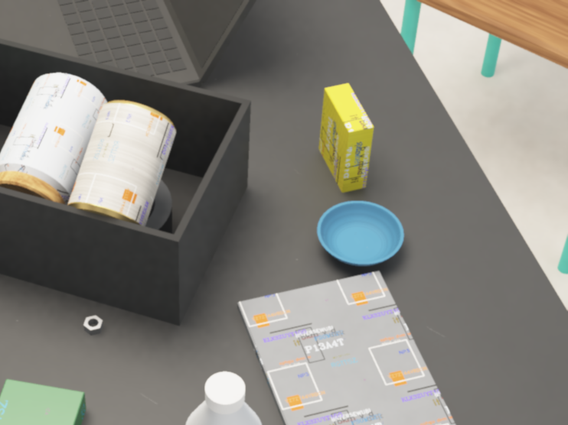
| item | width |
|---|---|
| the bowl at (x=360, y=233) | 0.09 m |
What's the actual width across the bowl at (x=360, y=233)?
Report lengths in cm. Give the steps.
Physical size ~ 9.0 cm, as given
There's nothing to calculate: the width is 9.0 cm.
